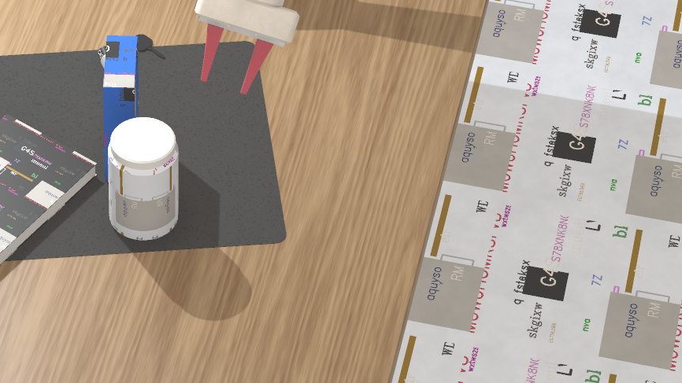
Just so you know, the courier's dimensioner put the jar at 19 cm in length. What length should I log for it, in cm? 19
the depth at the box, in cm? 401
